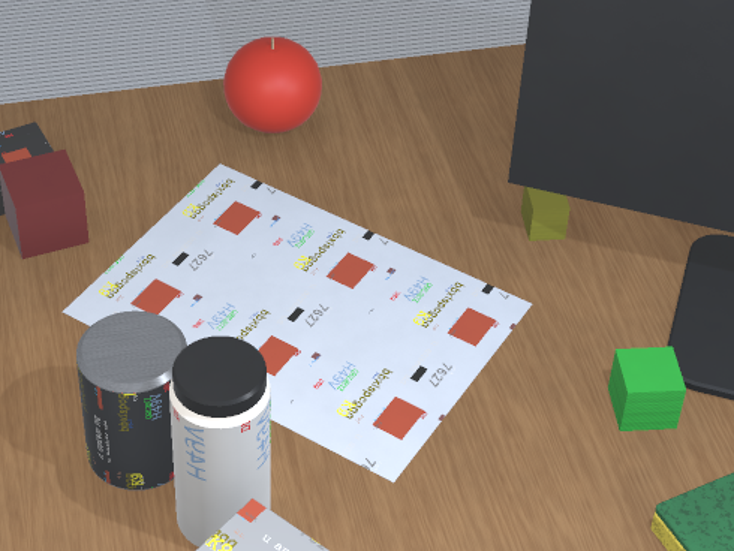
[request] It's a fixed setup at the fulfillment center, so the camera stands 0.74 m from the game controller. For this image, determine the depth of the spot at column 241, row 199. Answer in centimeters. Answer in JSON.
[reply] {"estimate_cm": 138.8}
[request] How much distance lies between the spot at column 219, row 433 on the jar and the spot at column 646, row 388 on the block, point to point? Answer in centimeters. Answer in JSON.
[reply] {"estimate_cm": 32.9}
